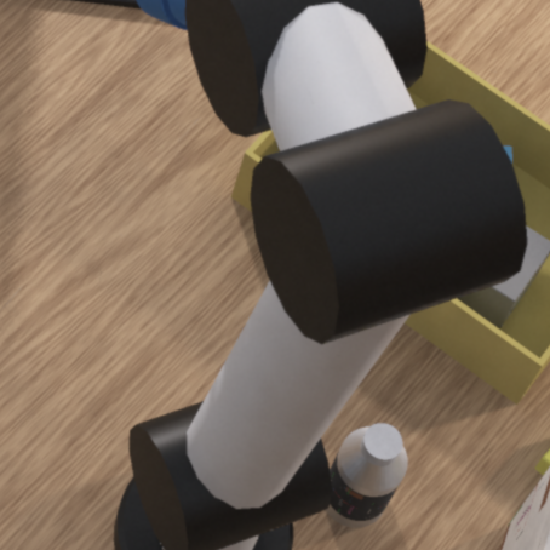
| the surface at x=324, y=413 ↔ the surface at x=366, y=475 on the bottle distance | 31.8cm |
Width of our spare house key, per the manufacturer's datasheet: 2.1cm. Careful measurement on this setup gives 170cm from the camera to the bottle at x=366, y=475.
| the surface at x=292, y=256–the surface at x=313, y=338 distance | 4.8cm |
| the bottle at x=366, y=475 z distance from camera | 170cm |
